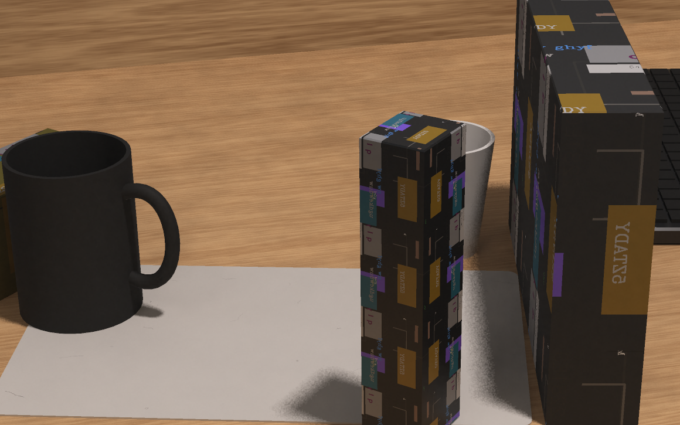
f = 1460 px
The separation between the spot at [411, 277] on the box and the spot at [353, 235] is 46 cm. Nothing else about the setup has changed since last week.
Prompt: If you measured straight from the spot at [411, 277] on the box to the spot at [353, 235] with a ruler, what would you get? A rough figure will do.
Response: 46 cm.

